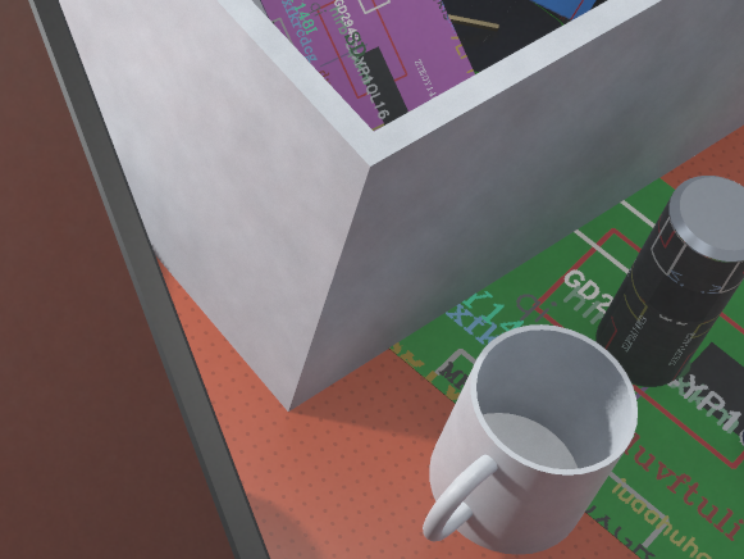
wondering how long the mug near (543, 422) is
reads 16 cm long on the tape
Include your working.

Real size = 16.0 cm, as given
There's nothing to calculate: the length is 16.0 cm.
